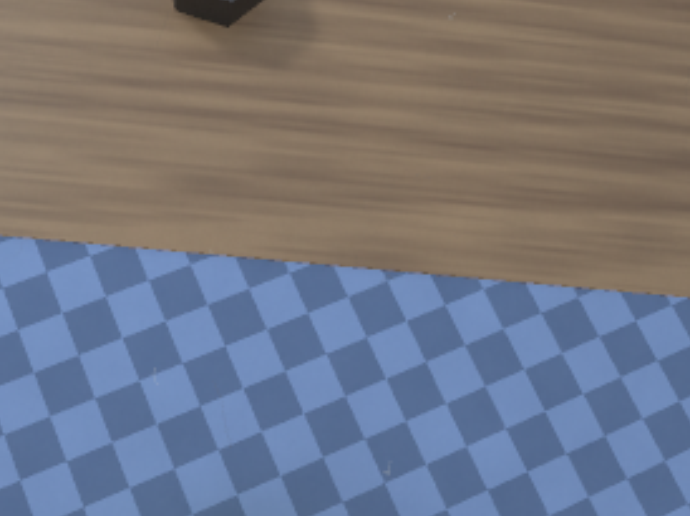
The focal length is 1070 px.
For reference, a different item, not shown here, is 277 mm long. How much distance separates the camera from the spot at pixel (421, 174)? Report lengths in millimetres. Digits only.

350

